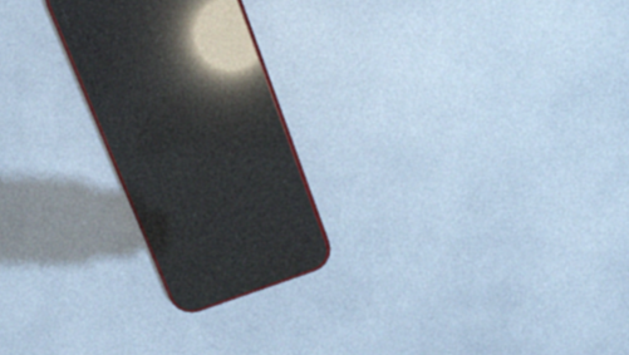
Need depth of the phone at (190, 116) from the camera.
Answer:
0.34 m
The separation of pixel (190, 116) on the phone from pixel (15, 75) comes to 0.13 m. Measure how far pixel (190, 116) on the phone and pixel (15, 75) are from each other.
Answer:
0.13 m
